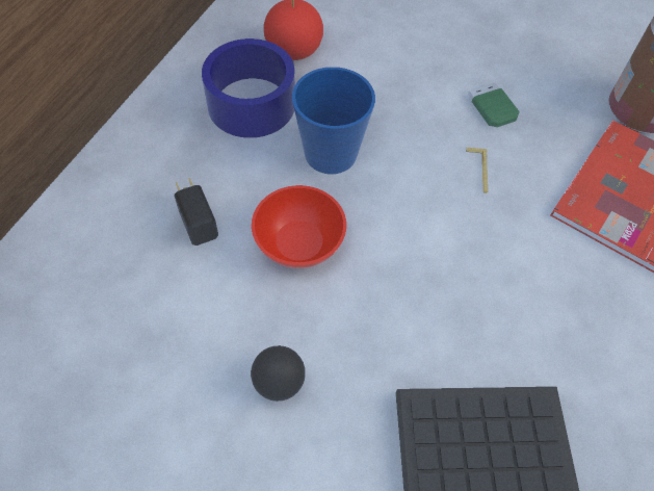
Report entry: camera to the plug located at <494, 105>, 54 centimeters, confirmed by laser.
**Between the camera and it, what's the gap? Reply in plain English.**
I'll go with the given 54 centimeters.

